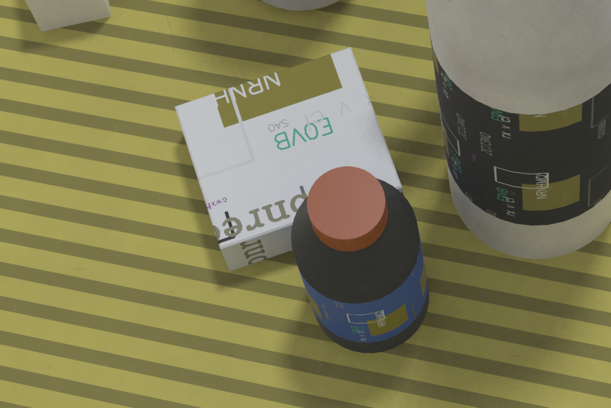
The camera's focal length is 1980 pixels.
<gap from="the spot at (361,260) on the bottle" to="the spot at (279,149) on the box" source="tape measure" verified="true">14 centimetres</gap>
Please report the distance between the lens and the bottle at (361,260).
102 centimetres
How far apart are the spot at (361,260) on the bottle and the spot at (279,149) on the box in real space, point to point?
14 centimetres
